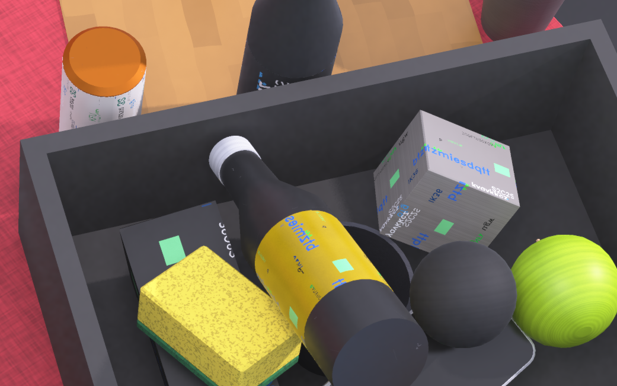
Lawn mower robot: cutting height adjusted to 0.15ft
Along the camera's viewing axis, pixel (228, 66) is 5ft out.
